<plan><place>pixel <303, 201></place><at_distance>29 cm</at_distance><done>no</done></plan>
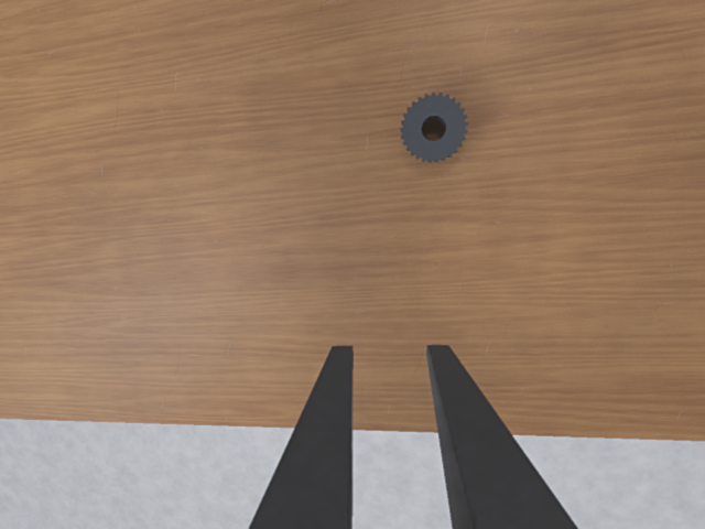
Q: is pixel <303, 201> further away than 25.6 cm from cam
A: No
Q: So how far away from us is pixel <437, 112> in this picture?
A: 17.2 cm
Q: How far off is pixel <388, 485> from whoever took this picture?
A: 129.6 cm
